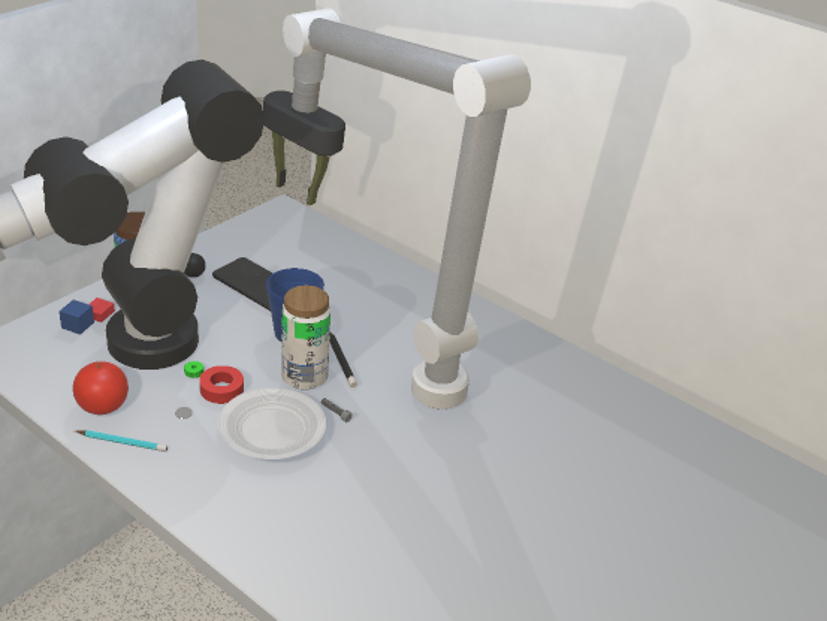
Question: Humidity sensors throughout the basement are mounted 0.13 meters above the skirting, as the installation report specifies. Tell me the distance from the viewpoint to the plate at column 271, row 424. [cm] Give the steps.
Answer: Actual size ≈ 14.2 cm
Endpoints: (219, 423), (325, 423)
Apparent size = 325 − 219 = 106 px
Focal length ≈ 1100 px
Distance from the camera = focal length × actual size ÷ apparent size = 1100 × 14.2 ÷ 106 = 147.4 cm
